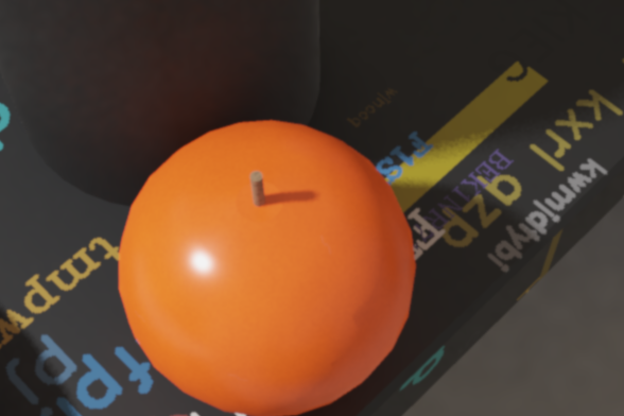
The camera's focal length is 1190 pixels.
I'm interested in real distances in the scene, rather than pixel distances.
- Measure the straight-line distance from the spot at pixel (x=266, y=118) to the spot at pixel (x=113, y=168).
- around 4 cm
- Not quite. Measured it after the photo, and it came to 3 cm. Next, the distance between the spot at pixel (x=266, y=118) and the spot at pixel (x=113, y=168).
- 3 cm
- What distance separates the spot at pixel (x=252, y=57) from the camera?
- around 20 cm
